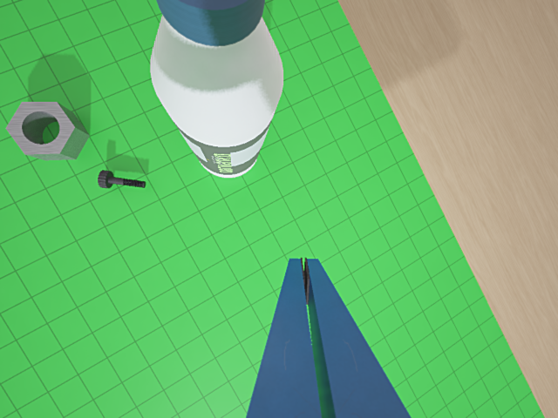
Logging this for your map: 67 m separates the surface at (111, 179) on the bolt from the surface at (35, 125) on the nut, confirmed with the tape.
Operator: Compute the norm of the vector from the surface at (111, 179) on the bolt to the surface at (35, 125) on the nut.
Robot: About 67 mm, going by the photo. Is 67 m a typo?
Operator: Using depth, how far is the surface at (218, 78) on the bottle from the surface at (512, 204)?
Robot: 1476 mm
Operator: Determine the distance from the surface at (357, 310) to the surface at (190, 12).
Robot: 253 mm
